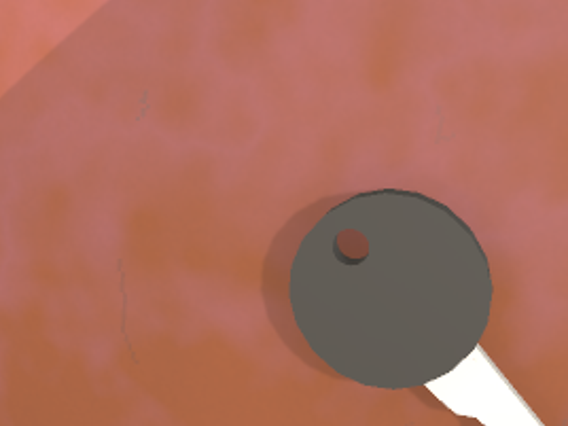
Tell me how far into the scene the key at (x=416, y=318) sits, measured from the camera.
about 3.6 in

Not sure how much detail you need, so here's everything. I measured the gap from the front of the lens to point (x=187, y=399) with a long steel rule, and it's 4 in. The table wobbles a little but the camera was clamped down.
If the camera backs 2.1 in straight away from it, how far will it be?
6.1 in

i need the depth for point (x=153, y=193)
about 3.8 in

